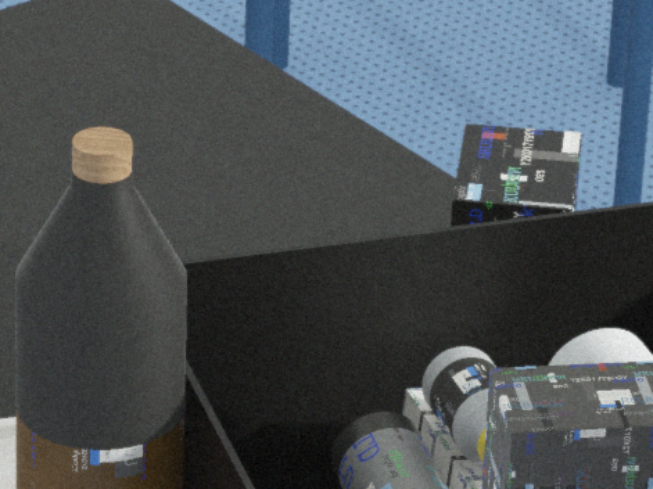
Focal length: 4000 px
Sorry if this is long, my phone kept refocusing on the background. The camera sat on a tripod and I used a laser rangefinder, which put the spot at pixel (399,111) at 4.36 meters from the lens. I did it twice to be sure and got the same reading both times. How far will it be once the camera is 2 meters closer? 2.36 meters.
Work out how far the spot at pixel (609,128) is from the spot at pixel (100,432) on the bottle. 2.36 meters.
